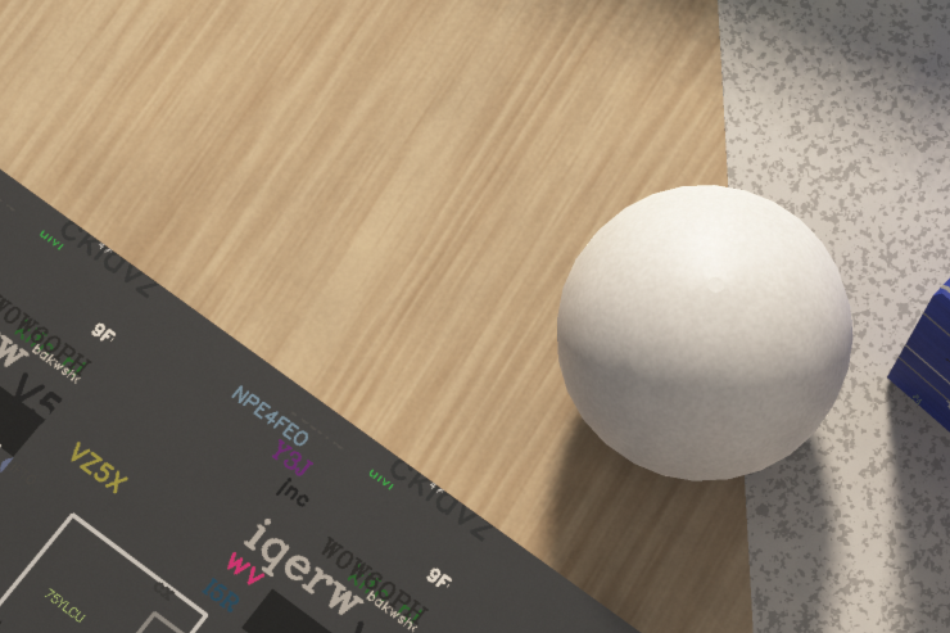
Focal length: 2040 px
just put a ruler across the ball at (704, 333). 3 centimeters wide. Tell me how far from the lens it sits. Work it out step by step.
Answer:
Real size = 3.0 cm (as stated)
Endpoints: (557, 341), (852, 324)
Apparent size = sqrt((852 - 557)**2 + (341 - 324)**2) = 295 px
Distance = focal length * real size / apparent size = 2040 * 3.0 / 295 = 20.7 cm
